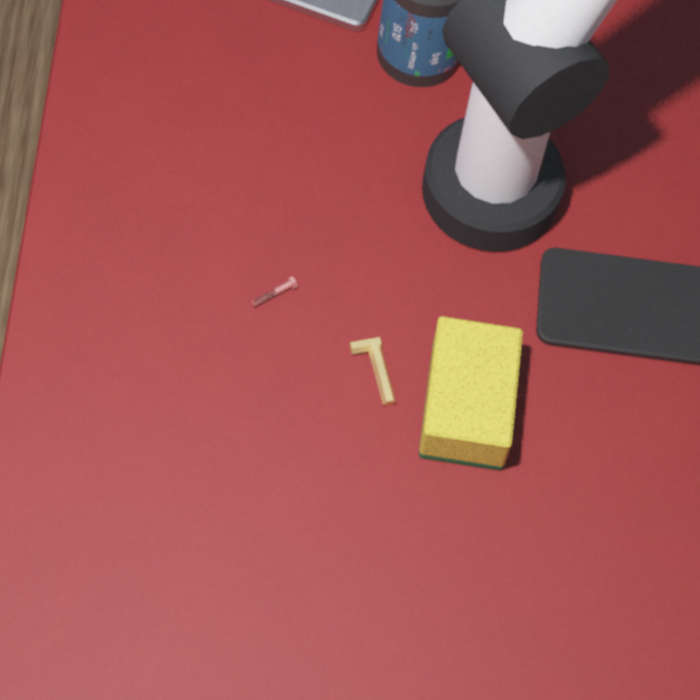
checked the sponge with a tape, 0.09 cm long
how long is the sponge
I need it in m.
0.09 cm can't be right. It looks like about 0.09 m.
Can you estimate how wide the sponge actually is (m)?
~0.06 m
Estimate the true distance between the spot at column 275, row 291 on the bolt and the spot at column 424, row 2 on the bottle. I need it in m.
~0.23 m
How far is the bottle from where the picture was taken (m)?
~1.41 m
